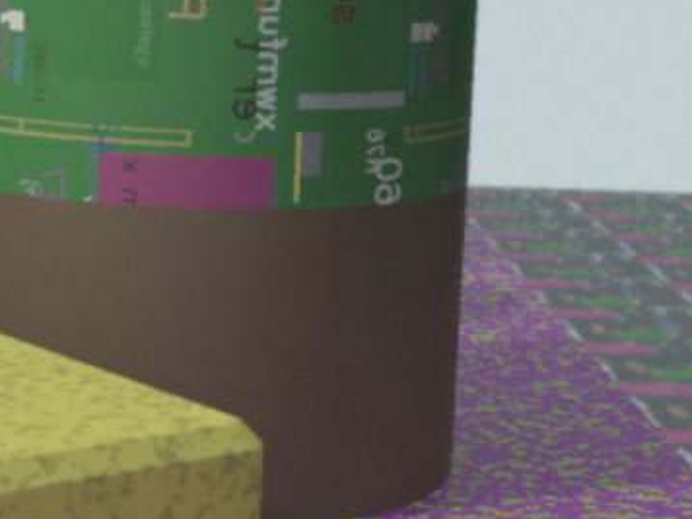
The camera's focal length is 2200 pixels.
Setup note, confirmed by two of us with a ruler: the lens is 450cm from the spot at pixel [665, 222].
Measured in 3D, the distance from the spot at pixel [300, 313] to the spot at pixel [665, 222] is 429cm.
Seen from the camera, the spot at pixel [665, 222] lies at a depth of 450cm.
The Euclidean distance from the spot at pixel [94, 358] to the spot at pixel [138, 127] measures 3cm.
